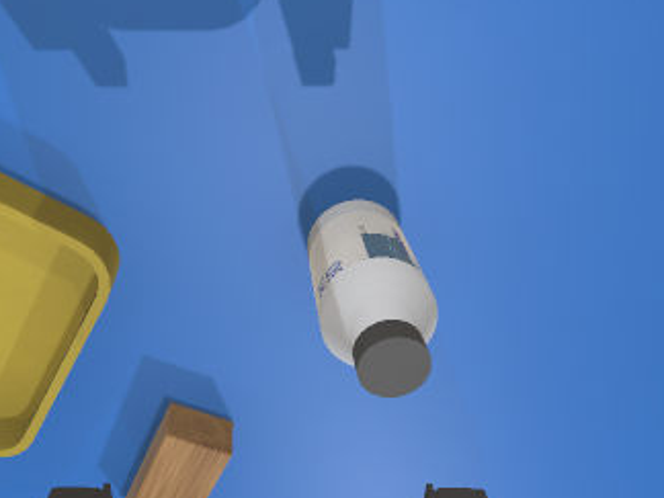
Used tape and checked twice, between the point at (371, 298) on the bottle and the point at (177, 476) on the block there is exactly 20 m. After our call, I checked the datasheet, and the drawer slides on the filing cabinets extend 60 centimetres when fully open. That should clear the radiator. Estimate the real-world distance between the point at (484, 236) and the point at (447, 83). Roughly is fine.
9 centimetres.
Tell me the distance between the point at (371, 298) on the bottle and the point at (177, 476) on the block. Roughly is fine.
About 20 centimetres, going by the photo. Is 20 m a typo?
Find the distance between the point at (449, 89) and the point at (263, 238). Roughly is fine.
12 centimetres.
